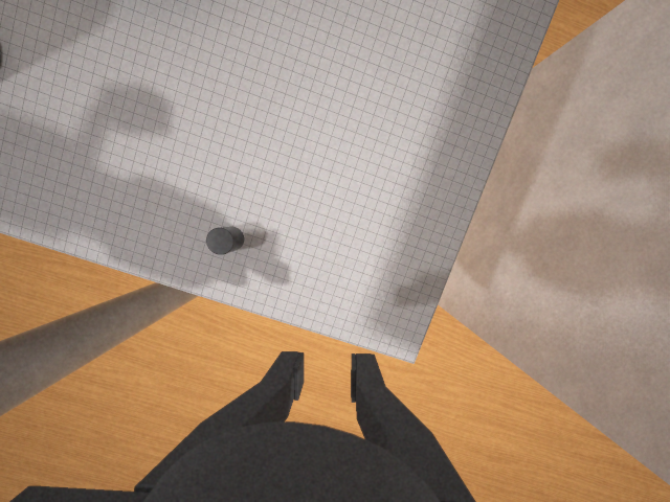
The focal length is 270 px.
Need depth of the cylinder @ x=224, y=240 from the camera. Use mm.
190mm
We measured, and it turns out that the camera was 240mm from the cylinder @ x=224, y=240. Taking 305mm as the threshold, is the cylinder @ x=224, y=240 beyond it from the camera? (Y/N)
N
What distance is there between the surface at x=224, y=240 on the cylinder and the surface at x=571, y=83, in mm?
752mm
